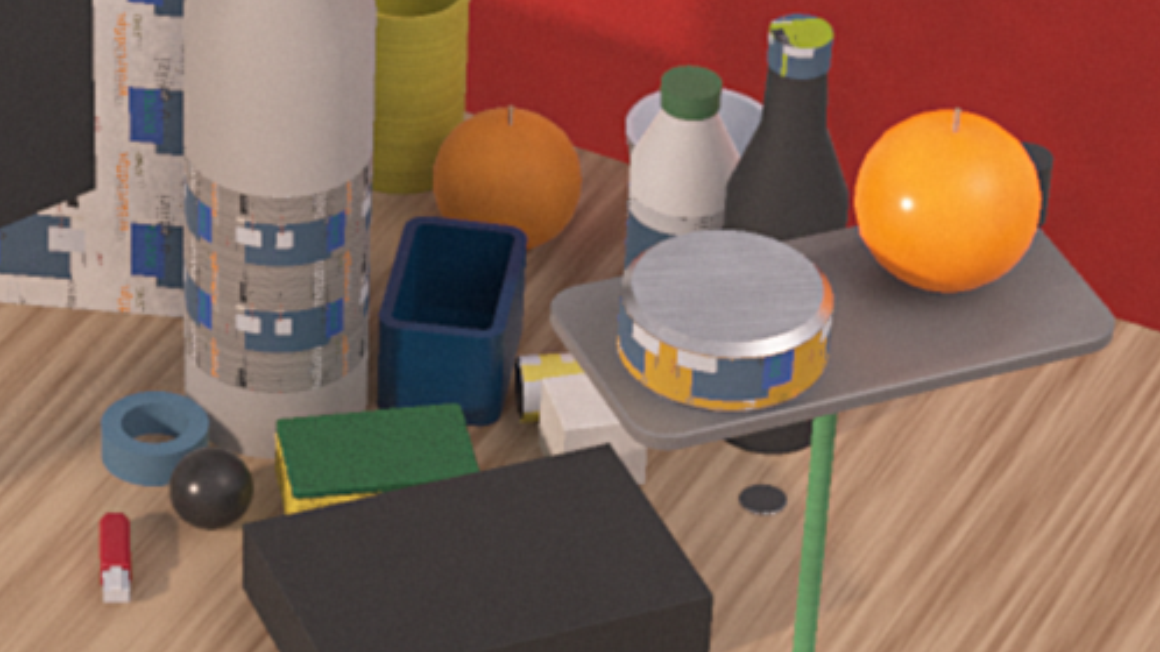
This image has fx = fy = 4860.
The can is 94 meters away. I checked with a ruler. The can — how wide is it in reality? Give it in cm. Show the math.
94 meters can't be right, so I'll go by the picture.
Distance ~ 193.4 cm
Endpoints: (620, 321), (830, 321)
Span in the image = 830 - 620 = 210 px
Physical span = distance * span in the image / focal length = 193.4 * 210 / 4860 = 8.4 cm
